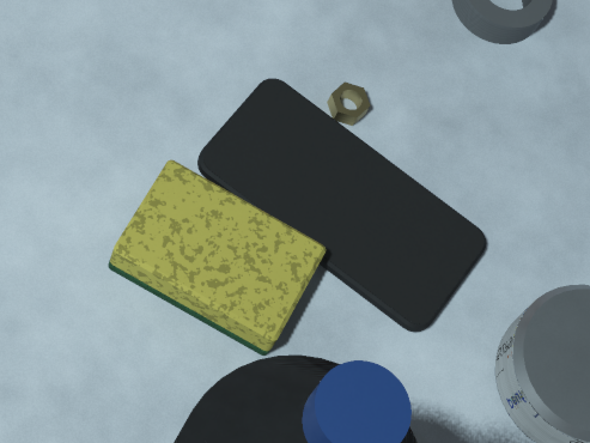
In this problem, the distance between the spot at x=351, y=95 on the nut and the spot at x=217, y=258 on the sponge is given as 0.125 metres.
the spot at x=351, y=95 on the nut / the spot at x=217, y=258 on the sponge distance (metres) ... 0.125
